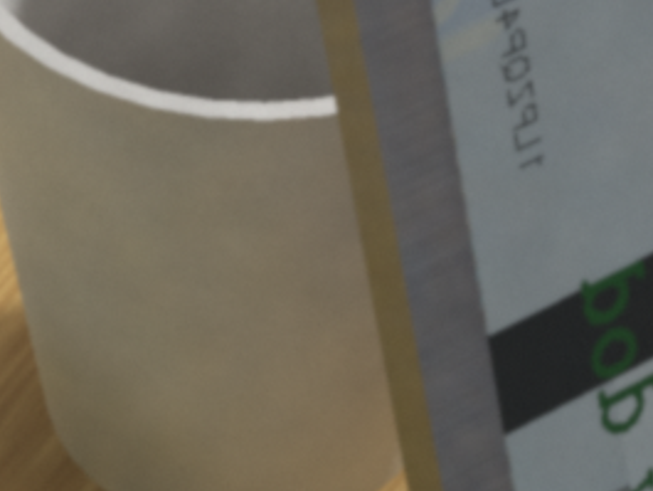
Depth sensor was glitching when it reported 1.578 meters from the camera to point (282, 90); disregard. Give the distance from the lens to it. 0.603 meters
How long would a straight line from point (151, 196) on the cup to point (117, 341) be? 0.039 meters
